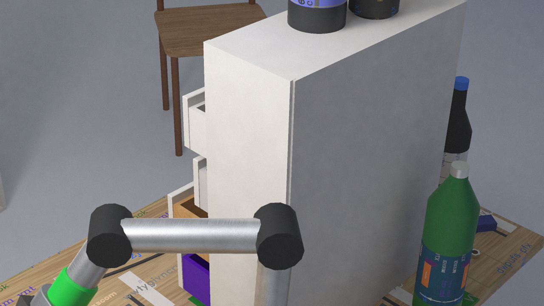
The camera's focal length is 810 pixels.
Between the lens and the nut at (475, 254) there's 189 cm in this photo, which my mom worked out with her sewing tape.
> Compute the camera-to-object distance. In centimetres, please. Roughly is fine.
189 cm
